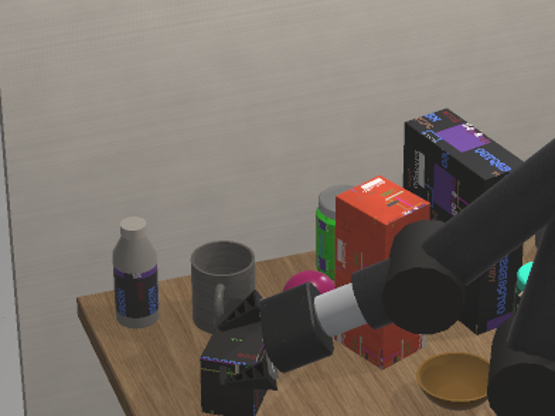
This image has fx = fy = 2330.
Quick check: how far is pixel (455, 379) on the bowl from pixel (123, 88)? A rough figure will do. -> It comes to 0.7m.
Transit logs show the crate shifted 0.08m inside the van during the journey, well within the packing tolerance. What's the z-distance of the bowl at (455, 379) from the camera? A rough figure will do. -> I'd say 2.6m.
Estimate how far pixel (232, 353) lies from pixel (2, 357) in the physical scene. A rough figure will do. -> About 1.7m.
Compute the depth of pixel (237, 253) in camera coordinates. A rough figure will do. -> I'd estimate 2.7m.
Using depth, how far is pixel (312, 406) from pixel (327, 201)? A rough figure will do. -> 0.3m or so.
